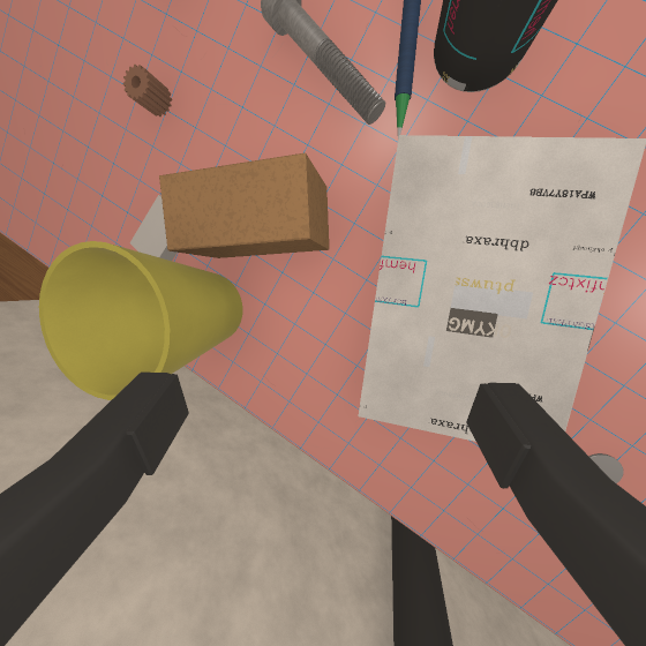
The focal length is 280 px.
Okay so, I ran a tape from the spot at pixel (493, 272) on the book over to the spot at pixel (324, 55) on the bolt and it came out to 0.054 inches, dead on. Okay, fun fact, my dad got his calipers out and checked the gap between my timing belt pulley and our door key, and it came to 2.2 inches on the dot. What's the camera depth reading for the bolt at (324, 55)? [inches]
7 inches

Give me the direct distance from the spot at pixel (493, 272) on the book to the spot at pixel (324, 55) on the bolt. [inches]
Roughly 6.7 inches. The 0.054 inches figure must have the wrong number or unit.

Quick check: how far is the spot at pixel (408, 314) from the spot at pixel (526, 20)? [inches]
5.8 inches

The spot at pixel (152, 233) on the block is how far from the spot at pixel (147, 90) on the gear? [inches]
3.9 inches

